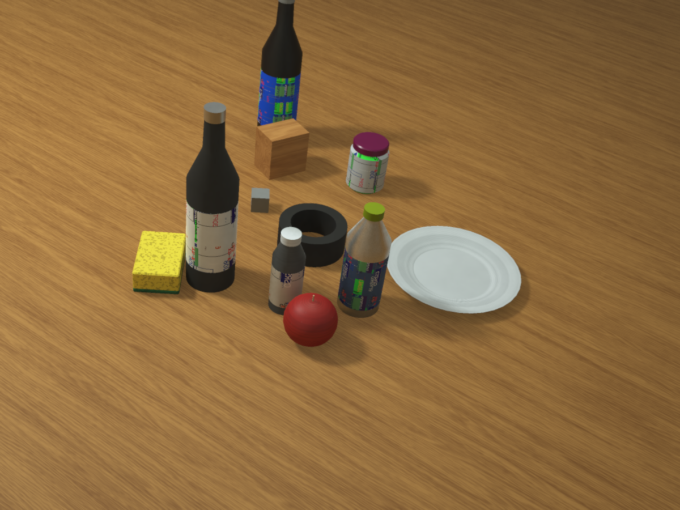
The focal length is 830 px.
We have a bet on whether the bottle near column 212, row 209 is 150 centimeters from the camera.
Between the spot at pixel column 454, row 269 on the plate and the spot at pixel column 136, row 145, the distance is 65 centimeters.
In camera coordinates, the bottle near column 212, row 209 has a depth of 118.9 centimeters.
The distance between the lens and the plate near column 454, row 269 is 139.7 centimeters.
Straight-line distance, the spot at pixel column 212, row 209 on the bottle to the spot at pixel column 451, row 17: 132.2 centimeters.
